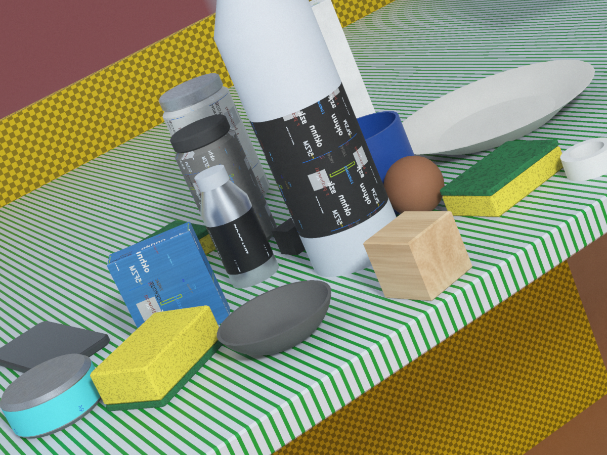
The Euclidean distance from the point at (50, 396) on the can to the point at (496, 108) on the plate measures 0.604 m.
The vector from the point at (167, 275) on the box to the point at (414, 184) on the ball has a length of 0.238 m.
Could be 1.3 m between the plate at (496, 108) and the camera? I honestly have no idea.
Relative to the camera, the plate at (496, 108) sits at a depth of 1.369 m.
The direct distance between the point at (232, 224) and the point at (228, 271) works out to 0.052 m.
